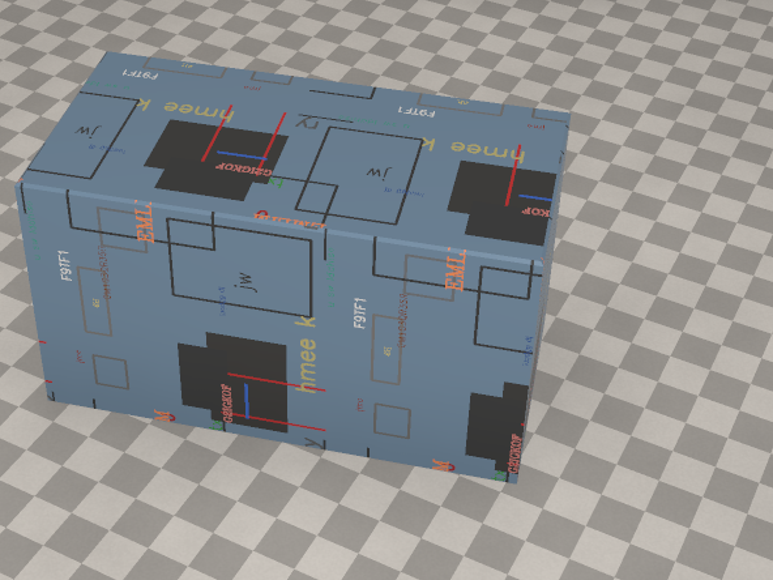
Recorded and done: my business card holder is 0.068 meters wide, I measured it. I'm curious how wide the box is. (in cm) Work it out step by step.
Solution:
Depth ≈ 35.0 cm
Opposite edges: (21, 228), (546, 298)
Size in the image = √((546 - 21)² + (298 - 228)²) = 530 px
Focal length ≈ 1440 px
Physical size = depth · size in the image / focal length = 35.0 · 530 / 1440 = 12.9 cm
